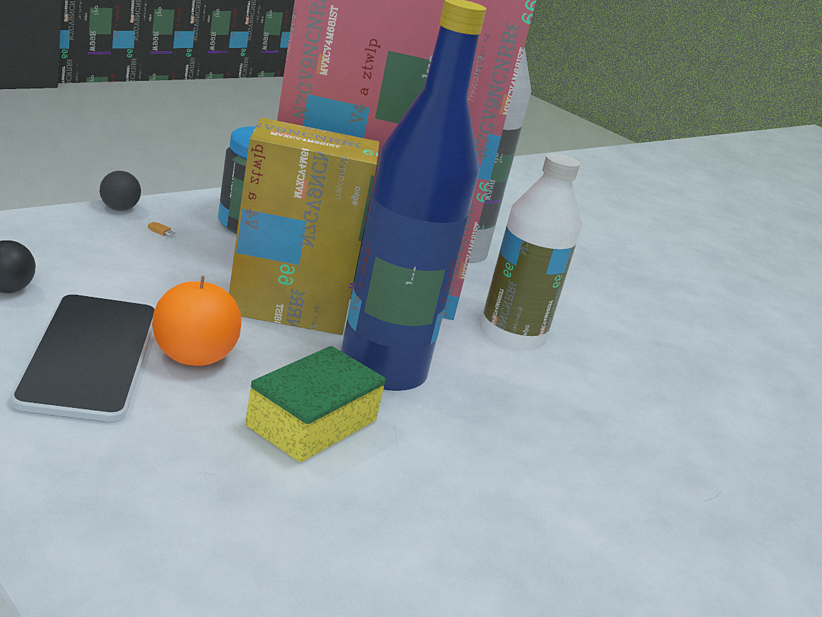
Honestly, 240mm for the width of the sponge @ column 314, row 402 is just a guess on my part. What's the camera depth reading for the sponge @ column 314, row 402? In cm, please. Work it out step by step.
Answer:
Actual size ≈ 6.7 cm
Opposite edges: (293, 362), (337, 441)
Size in pixels = √((337 − 293)² + (441 − 362)²) = 90 px
Focal length ≈ 980 px
Distance from the camera = focal length × actual size / size in pixels = 980 × 6.7 / 90 = 73.0 cm
